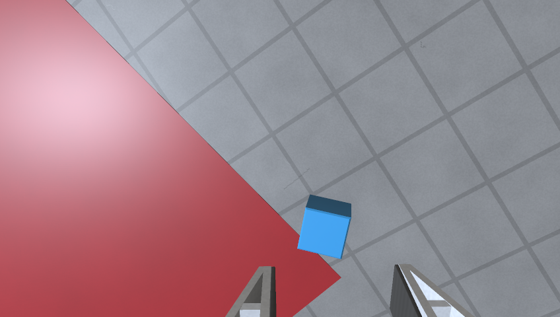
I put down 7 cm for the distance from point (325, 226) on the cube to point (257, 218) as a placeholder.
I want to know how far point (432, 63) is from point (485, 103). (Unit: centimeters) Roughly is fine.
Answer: I'd say 3 cm.
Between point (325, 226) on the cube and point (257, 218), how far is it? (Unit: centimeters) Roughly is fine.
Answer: 4 cm or so.
